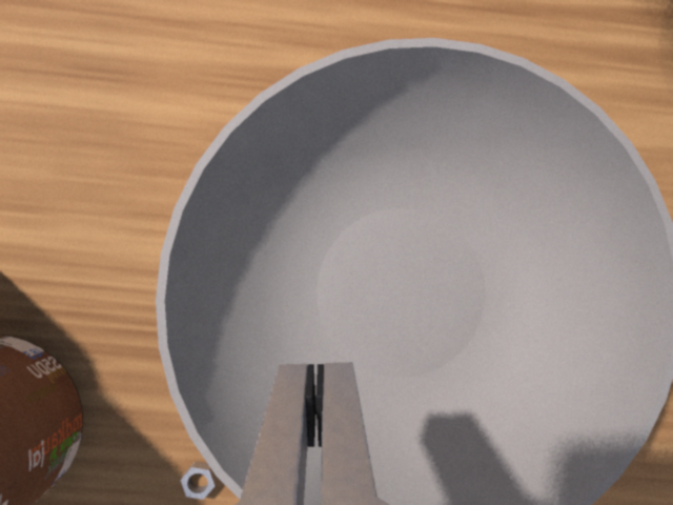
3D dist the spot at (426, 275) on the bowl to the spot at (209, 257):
9 centimeters
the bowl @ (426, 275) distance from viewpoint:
23 centimeters
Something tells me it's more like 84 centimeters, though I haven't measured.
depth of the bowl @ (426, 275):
23 centimeters
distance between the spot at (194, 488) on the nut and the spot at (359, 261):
12 centimeters
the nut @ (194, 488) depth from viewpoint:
23 centimeters
